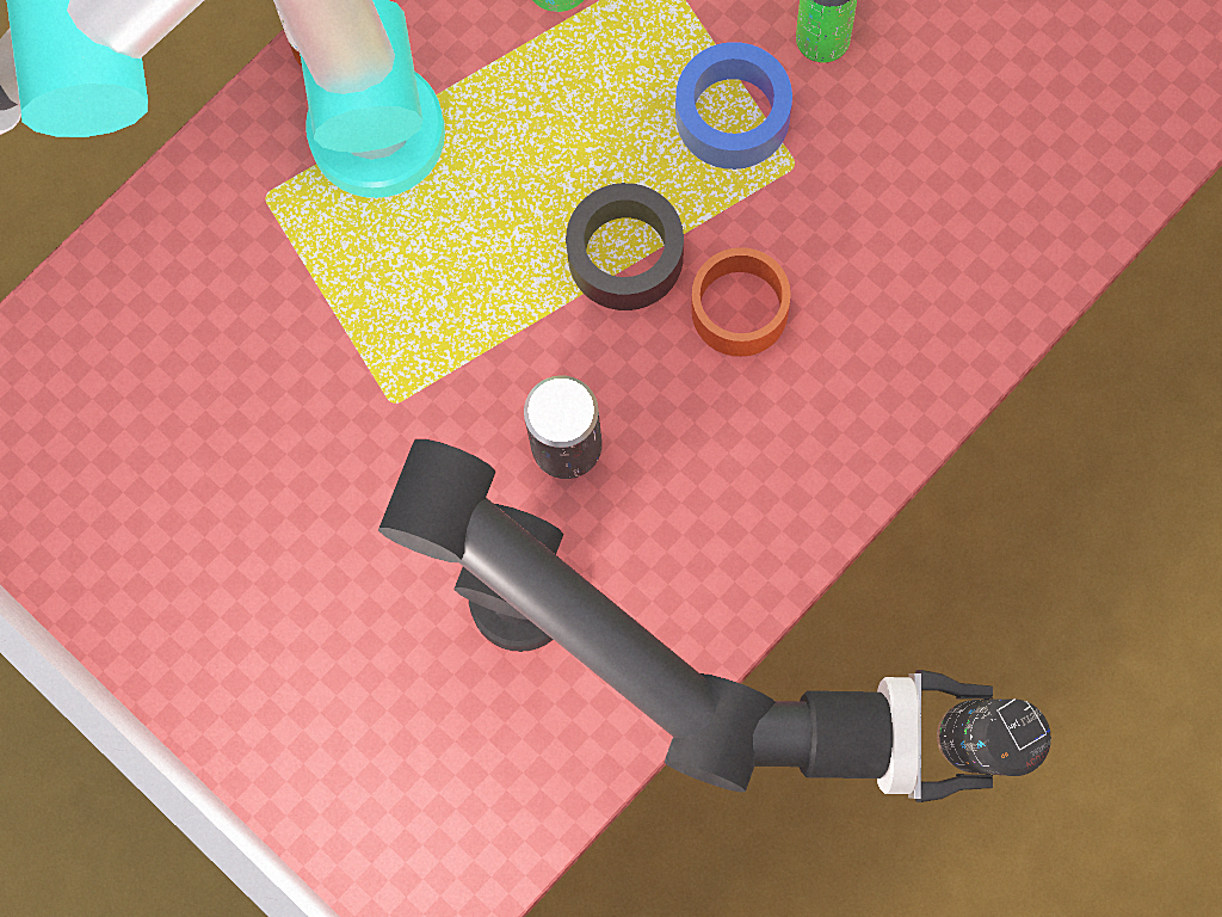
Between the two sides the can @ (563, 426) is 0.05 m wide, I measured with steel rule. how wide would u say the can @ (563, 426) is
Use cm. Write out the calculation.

True size ~ 5.0 cm (from the question)
There's nothing to calculate: the width is 5.0 cm.
